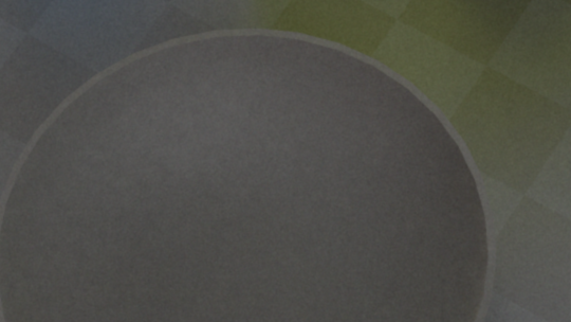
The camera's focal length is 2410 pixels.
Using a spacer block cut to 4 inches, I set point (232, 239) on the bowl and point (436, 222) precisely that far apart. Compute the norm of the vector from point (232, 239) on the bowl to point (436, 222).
4 inches.

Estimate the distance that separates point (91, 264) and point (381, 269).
5.5 inches.

